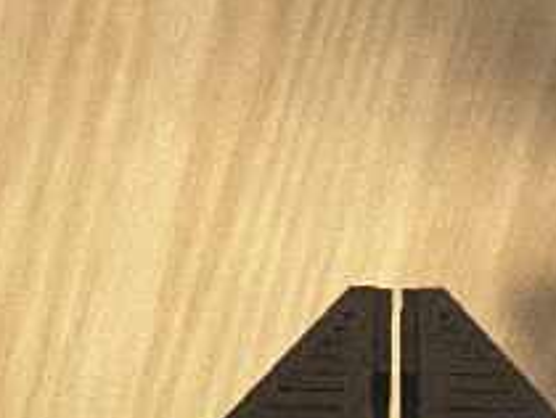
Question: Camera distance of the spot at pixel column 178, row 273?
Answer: Around 26.6 cm

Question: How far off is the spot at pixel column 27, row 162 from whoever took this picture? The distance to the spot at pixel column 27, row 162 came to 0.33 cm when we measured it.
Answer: That 0.33 cm doesn't fit this picture. I'd estimate 27.1 cm.

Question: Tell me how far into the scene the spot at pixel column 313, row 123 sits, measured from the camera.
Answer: Around 25.7 cm

